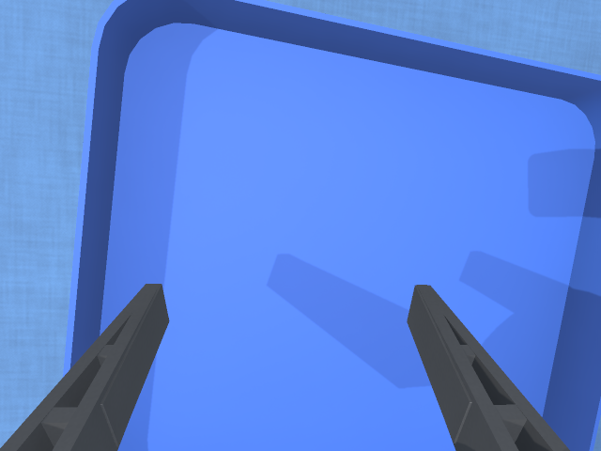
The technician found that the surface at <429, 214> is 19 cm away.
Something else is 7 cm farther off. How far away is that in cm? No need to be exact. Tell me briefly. Going by the figure you gave, it's 26 cm.
